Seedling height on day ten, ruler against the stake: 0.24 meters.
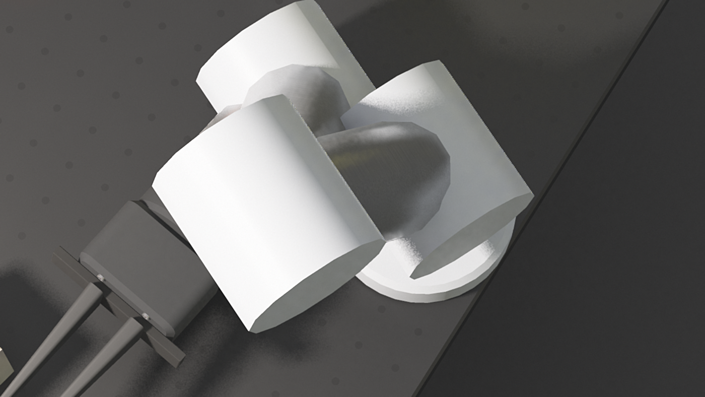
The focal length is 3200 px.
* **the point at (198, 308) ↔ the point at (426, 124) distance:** 0.17 meters
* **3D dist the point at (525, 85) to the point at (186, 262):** 0.26 meters
